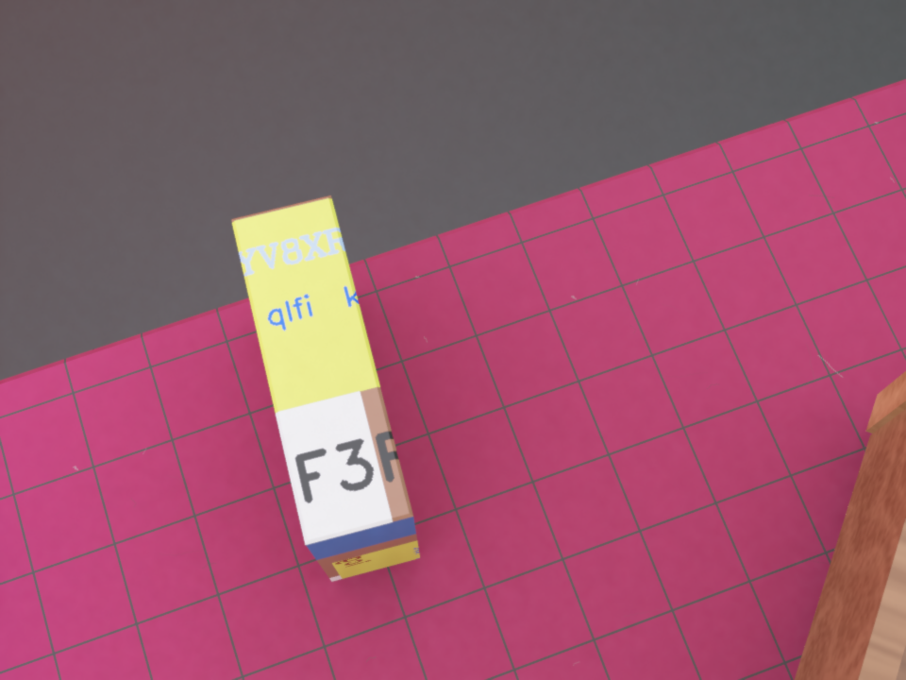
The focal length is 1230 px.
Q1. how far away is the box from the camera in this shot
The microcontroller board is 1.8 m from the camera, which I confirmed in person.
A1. 0.305 m

